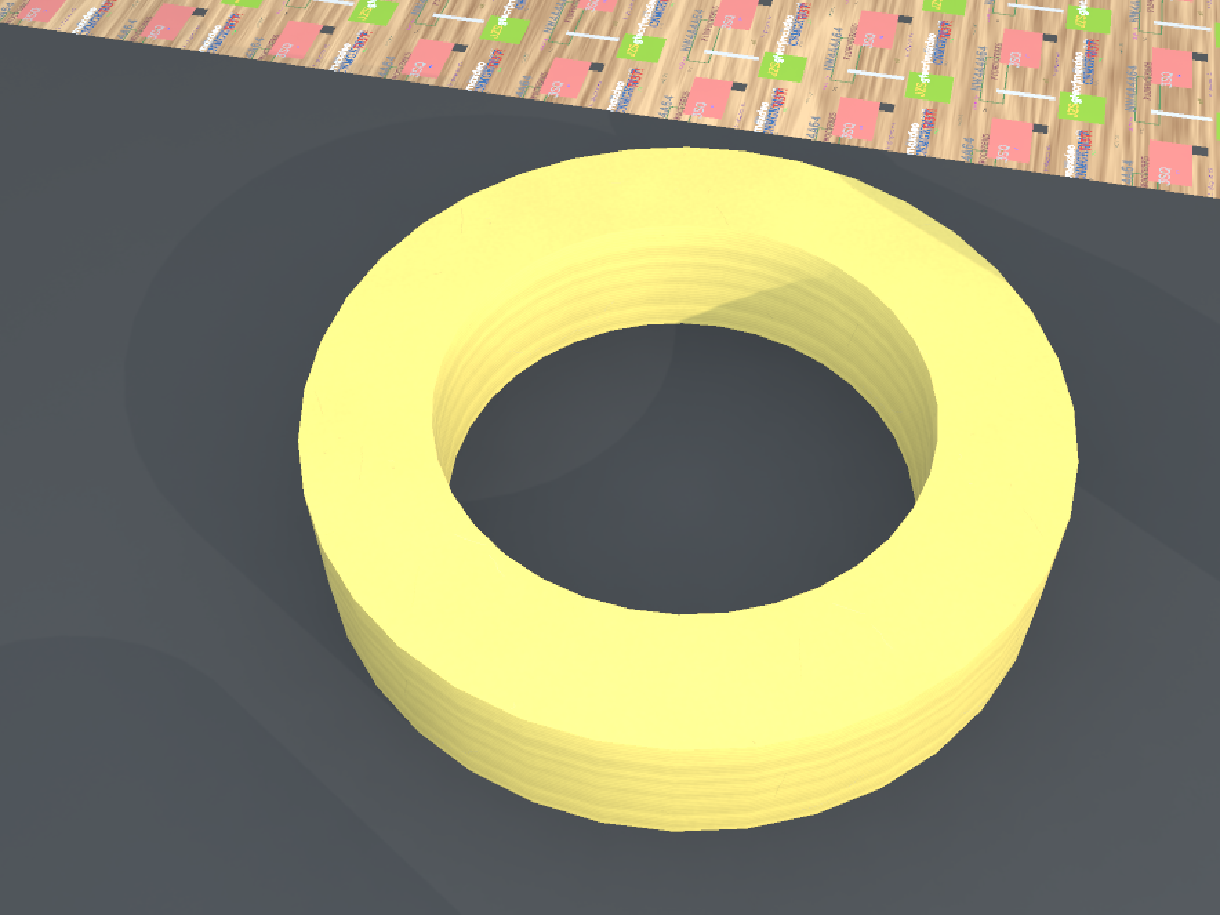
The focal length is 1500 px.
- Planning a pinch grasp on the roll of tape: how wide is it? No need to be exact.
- ~0.11 m
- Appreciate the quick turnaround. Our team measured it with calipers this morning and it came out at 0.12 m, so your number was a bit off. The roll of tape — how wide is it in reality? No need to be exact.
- 0.12 m
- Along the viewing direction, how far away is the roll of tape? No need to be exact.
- ~0.21 m
